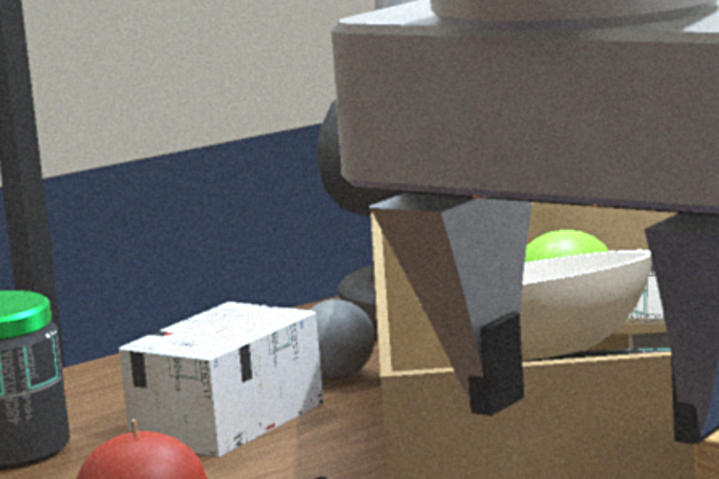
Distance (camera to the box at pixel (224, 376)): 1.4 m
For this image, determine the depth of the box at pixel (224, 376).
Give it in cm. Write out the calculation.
Distance from the camera = 140.0 cm (as stated)
No estimate is needed, so the answer is 140.0 cm.
